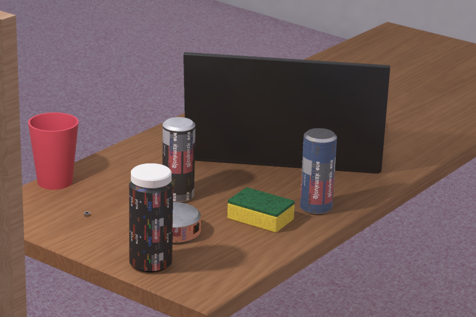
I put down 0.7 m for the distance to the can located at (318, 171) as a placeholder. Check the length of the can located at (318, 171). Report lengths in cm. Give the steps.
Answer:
Depth ≈ 221.9 cm
Edges: (316, 214), (320, 128)
Span in pixels = √((320 - 316)² + (214 - 128)²) = 86 px
Focal length ≈ 1380 px
Real span = depth · span in pixels / focal length = 221.9 · 86 / 1380 = 13.8 cm
